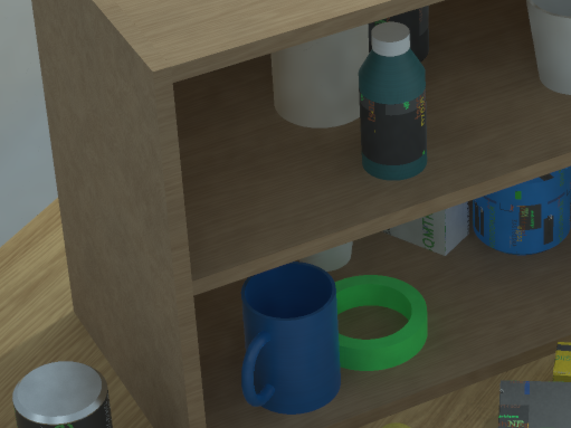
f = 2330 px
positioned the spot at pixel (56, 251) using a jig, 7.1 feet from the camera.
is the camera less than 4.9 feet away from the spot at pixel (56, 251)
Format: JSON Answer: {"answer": false}
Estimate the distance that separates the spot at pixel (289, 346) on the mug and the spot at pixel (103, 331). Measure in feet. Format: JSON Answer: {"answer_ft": 0.6}
